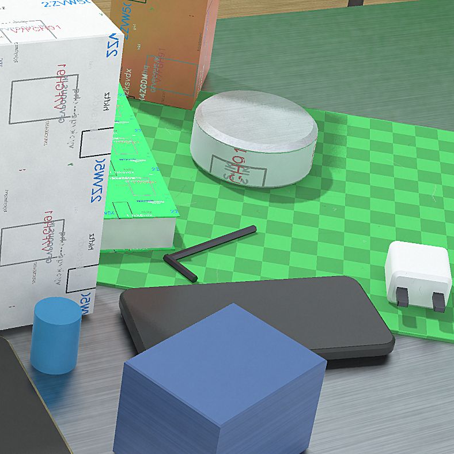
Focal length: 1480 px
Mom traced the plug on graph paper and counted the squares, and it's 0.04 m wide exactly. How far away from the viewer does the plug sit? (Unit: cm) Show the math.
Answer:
Actual size = 4.0 cm (from the question)
Edges: (385, 271), (451, 281)
Apparent size = sqrt((451 - 385)^2 + (281 - 271)^2) = 67 px
Depth = focal length * actual size / apparent size = 1480 * 4.0 / 67 = 88.4 cm
